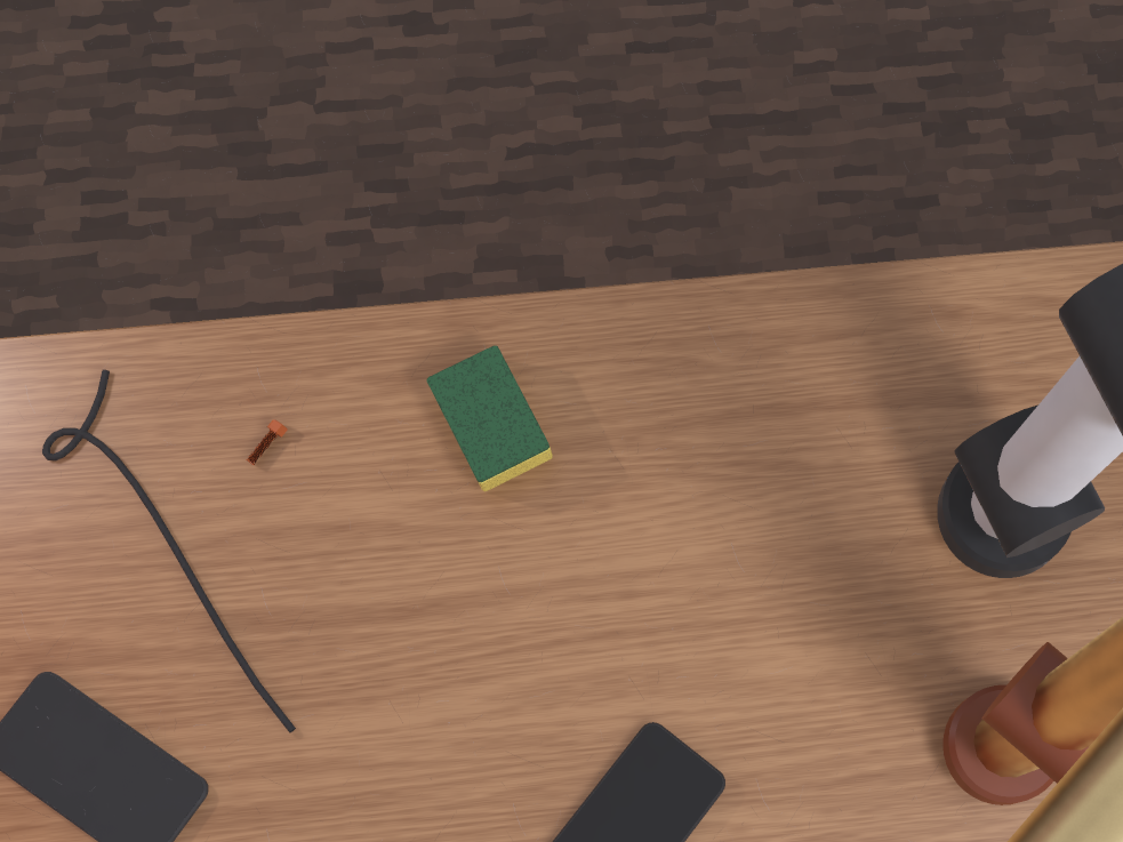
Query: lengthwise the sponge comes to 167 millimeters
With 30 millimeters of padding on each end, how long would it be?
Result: That comes to 227 millimeters.
